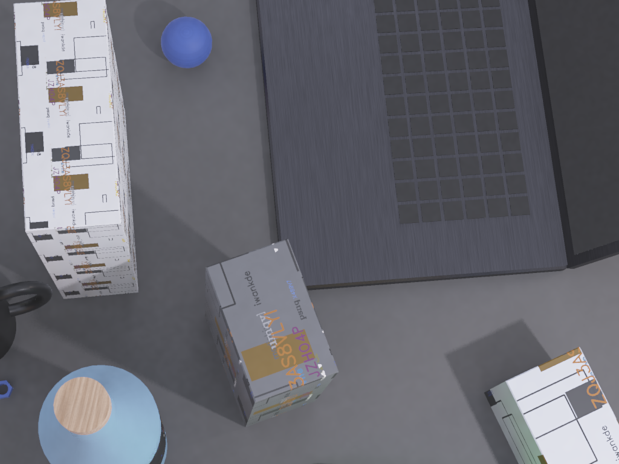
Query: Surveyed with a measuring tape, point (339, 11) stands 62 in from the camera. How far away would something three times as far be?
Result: That comes to 186 in.
